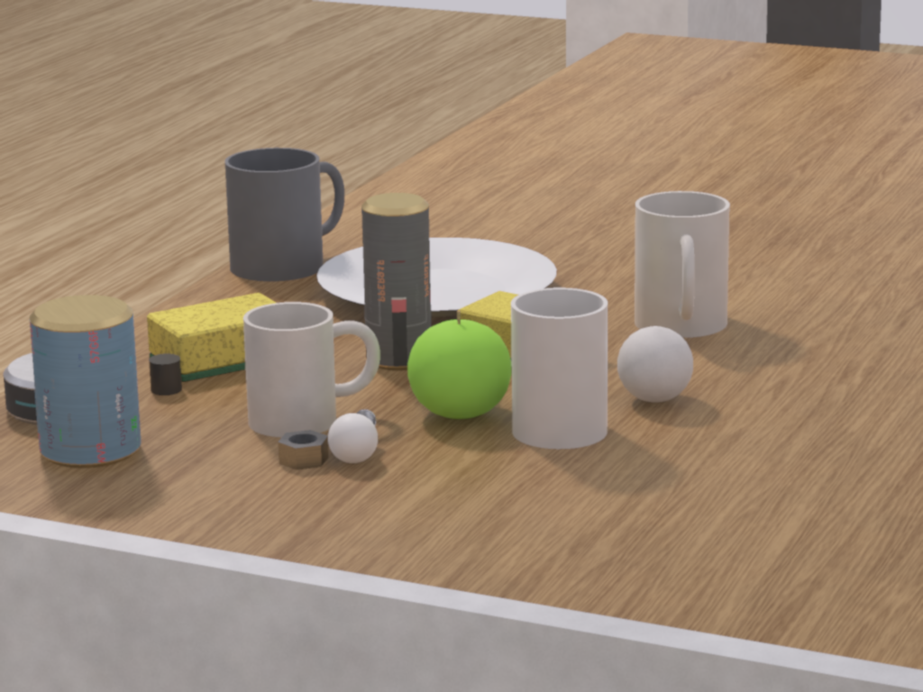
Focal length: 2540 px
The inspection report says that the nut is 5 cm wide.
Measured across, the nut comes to 5 cm.
